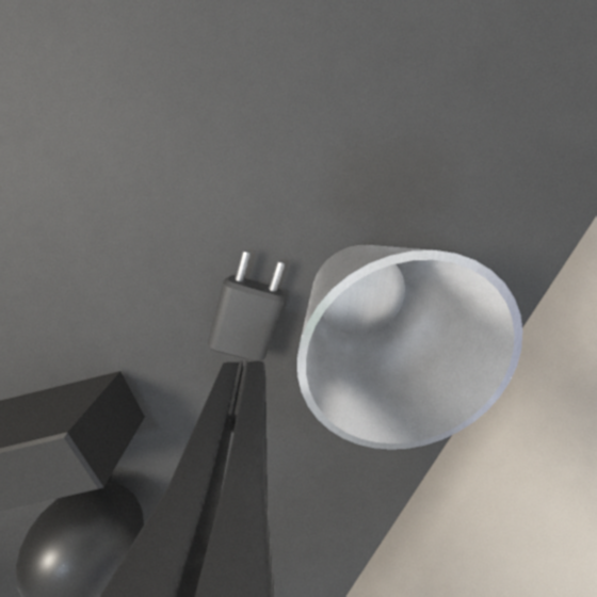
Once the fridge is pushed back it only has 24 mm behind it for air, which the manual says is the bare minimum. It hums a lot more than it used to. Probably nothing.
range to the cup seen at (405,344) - 168 mm
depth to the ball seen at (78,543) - 173 mm
